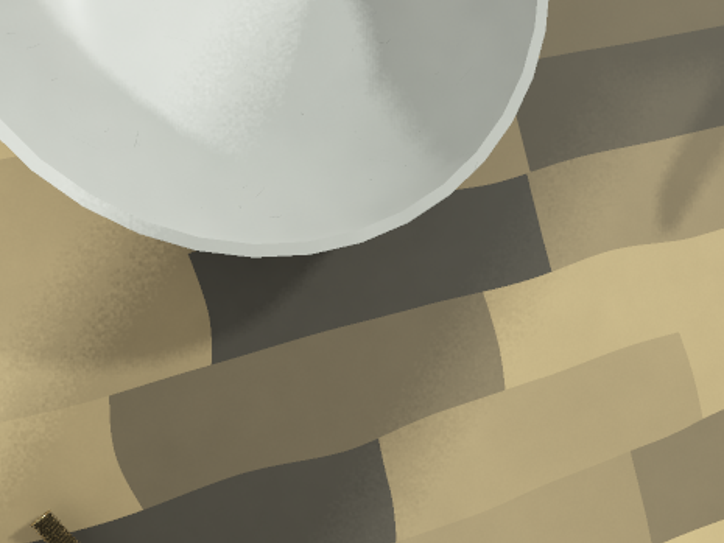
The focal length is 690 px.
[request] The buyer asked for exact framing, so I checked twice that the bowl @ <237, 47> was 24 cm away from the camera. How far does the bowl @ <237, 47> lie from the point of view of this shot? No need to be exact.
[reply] 24 cm
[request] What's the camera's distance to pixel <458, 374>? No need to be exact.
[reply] 25 cm
